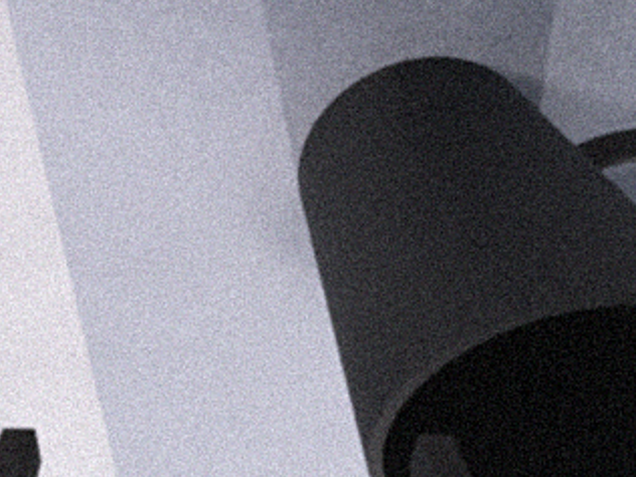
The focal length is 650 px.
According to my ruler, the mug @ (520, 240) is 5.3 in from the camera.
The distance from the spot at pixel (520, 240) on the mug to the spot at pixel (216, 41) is 4.3 in.
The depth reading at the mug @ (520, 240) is 5.3 in.
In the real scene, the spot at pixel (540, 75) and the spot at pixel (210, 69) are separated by 4.1 in, point to point.
